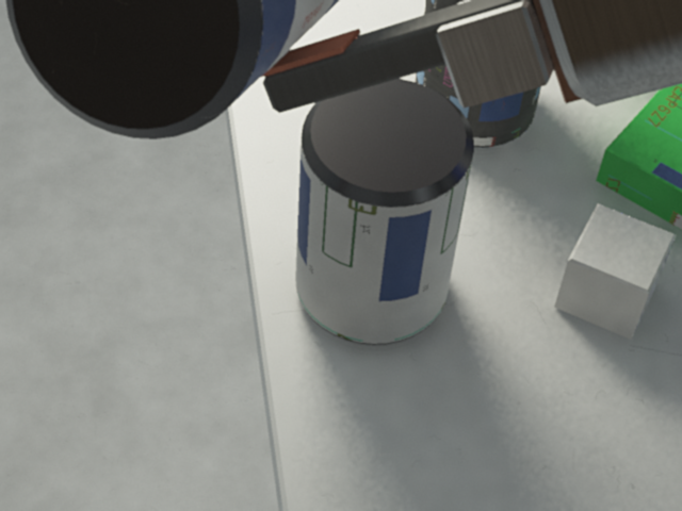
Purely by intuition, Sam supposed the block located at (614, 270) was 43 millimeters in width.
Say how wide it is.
40 millimeters
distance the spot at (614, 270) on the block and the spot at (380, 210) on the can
130 millimeters
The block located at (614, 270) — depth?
629 millimeters
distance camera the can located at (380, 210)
565 millimeters
